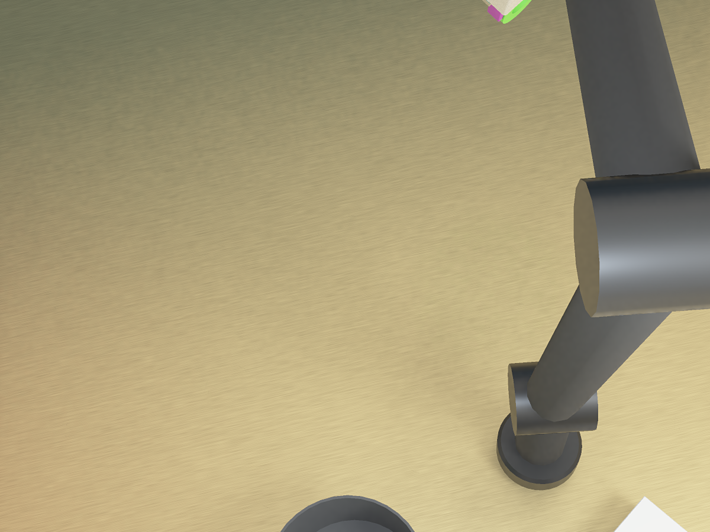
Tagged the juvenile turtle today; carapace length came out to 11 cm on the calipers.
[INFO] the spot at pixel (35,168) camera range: 143 cm.
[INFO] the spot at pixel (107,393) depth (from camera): 126 cm.
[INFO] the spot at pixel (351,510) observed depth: 113 cm.
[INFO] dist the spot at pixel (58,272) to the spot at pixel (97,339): 12 cm.
